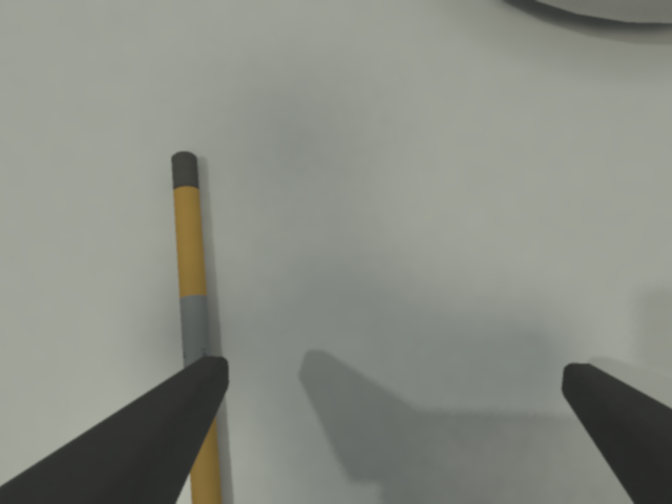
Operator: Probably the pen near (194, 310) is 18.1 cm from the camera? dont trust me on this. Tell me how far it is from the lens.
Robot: 18.4 cm
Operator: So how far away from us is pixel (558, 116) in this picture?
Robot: 19.3 cm
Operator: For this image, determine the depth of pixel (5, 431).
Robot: 19.1 cm
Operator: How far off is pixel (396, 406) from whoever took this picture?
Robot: 17.5 cm
